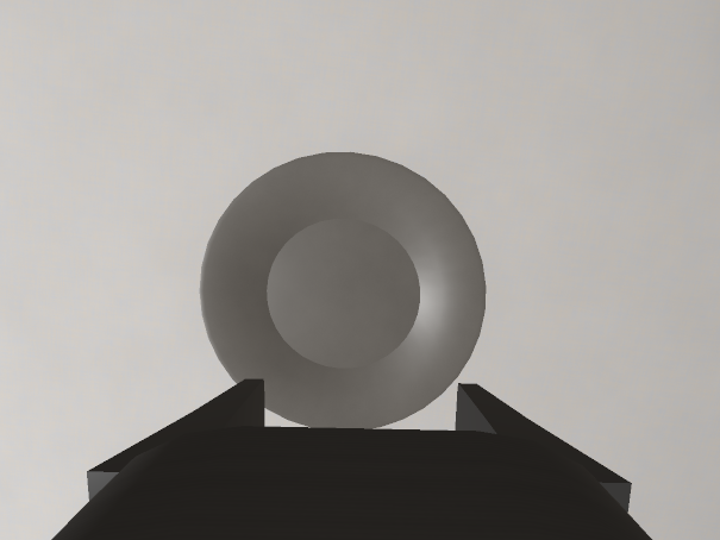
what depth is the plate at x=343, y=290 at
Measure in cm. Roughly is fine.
24
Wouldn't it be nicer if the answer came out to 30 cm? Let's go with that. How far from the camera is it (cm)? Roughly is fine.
24
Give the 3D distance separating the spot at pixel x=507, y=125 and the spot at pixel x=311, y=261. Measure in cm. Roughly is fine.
15
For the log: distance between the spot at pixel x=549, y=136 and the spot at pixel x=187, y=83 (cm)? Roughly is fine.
23
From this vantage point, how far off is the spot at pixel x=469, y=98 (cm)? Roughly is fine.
22
